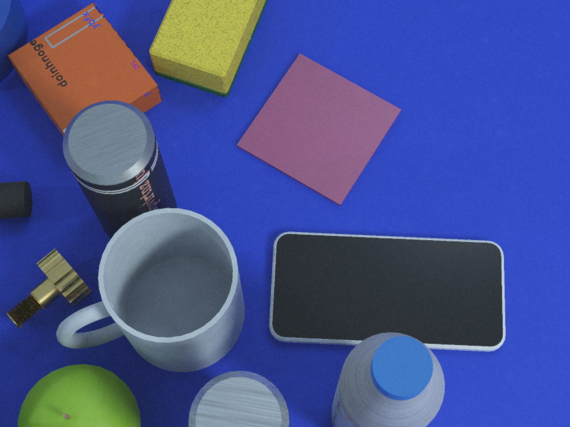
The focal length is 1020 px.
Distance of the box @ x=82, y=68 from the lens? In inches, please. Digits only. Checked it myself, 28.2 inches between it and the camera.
28.2

